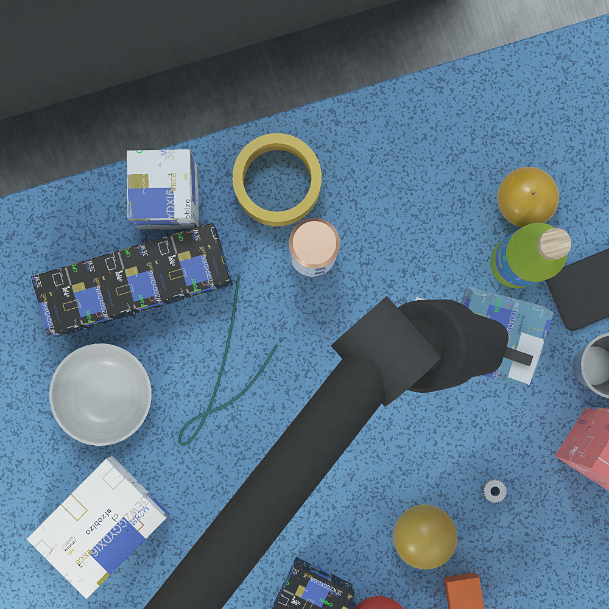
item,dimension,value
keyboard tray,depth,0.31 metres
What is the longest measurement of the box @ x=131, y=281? approx. 0.21 metres
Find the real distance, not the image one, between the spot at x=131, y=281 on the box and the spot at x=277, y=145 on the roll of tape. approx. 0.22 metres
